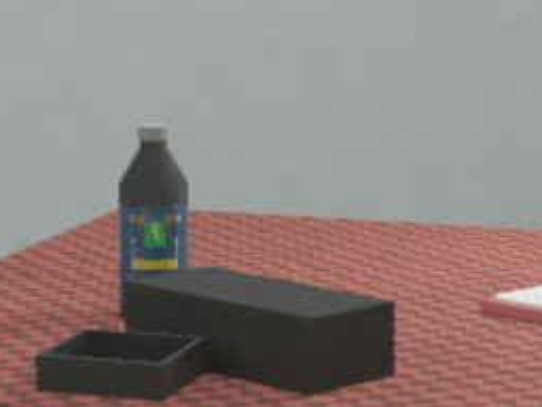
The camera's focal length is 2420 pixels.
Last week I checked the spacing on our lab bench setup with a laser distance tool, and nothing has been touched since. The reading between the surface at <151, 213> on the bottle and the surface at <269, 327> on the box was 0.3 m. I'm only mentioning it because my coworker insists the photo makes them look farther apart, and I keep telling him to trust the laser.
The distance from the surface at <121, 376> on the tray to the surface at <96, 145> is 2.7 m.
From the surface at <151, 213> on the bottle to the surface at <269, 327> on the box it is 0.3 m.
